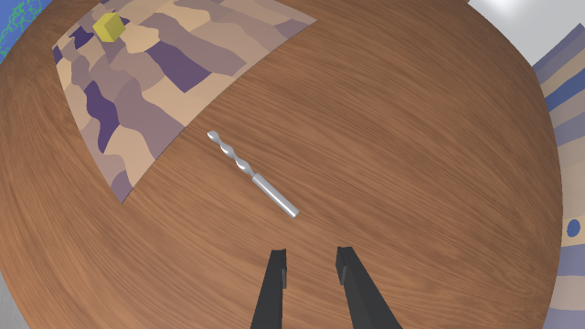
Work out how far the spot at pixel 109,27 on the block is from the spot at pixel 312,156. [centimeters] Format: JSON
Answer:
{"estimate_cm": 25.5}
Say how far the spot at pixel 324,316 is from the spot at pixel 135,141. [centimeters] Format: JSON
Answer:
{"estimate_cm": 17.3}
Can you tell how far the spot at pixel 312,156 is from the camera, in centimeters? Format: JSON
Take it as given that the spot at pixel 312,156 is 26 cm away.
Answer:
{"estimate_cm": 26}
